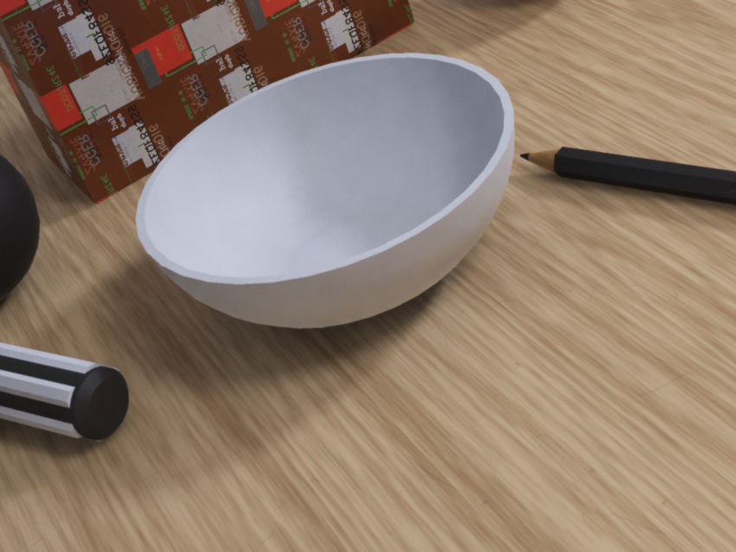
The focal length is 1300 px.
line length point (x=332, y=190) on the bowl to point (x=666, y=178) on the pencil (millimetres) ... 123
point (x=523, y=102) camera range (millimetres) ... 502
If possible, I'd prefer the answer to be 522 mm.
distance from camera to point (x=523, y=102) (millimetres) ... 502
